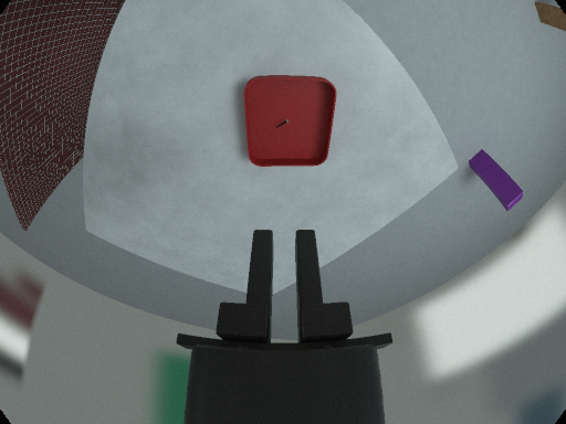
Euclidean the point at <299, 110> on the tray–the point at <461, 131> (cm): 149.6
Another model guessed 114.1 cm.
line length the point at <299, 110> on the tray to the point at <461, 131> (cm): 149.6
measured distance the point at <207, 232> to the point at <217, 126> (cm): 25.8
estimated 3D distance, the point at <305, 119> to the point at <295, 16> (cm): 15.3
